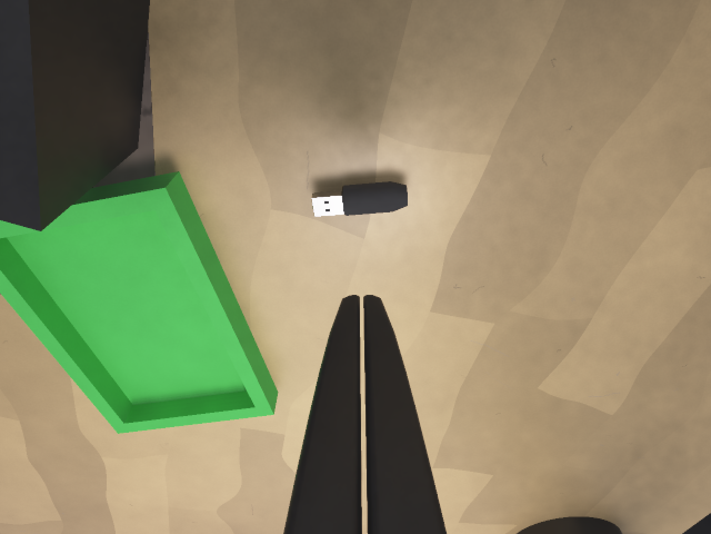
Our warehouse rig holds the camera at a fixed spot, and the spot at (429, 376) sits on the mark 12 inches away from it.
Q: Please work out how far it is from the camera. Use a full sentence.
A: Along the camera's viewing axis, the spot at (429, 376) is 12 inches out.
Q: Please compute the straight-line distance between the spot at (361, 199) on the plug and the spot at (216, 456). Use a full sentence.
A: Going straight from the spot at (361, 199) on the plug to the spot at (216, 456) covers 11 inches.
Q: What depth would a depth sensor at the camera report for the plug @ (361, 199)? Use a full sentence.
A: The scene depth at the plug @ (361, 199) is 8 inches.
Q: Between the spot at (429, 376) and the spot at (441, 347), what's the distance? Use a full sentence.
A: The segment joining the spot at (429, 376) and the spot at (441, 347) has a length of 1 inch.
